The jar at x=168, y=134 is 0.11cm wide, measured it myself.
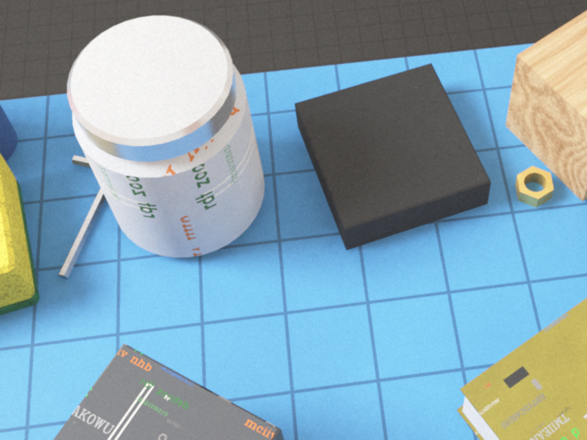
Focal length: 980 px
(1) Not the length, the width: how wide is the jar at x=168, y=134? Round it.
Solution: About 7cm, going by the photo. Is 0.11cm a typo?
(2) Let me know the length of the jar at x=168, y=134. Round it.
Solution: ~11cm.
